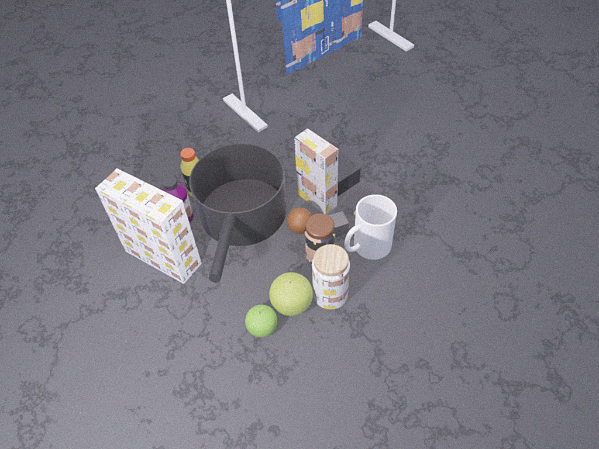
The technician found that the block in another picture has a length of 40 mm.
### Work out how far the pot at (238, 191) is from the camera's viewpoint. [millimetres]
Depth: 1317 mm.

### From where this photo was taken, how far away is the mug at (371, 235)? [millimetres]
The camera is 1128 mm from the mug at (371, 235).

